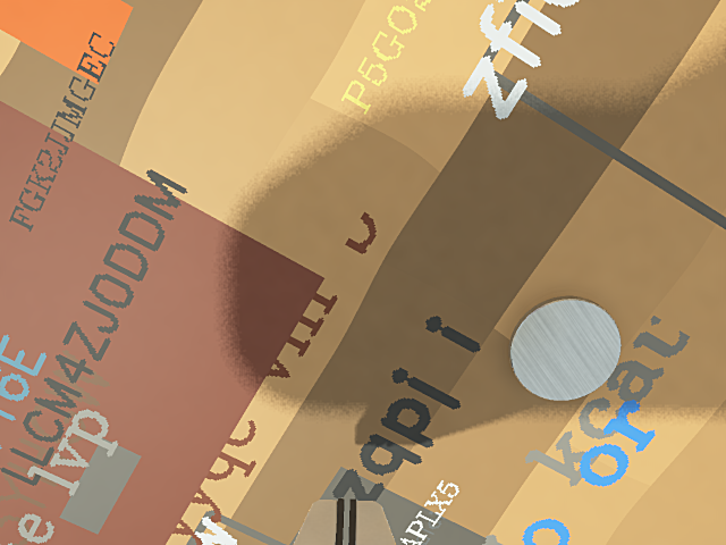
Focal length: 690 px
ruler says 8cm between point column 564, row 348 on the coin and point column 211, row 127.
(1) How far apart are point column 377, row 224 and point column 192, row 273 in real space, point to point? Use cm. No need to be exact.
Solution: 4cm
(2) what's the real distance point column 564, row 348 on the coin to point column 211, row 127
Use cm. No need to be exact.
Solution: 8cm
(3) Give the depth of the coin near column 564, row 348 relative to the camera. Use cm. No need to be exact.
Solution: 14cm
